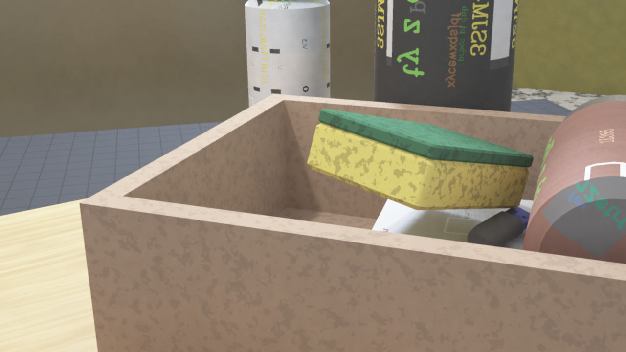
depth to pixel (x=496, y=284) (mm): 257
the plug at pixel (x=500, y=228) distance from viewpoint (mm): 348
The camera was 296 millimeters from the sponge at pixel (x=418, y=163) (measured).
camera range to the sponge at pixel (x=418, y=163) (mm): 296
